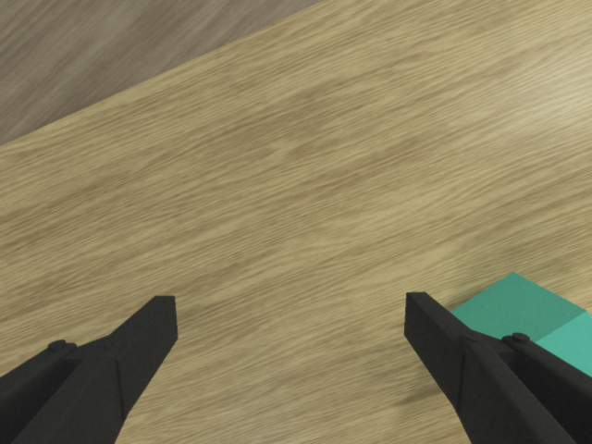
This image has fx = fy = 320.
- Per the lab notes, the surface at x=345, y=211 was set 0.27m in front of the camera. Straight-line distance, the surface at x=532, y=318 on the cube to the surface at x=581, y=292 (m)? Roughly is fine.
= 0.1
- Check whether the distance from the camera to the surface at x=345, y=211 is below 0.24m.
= no
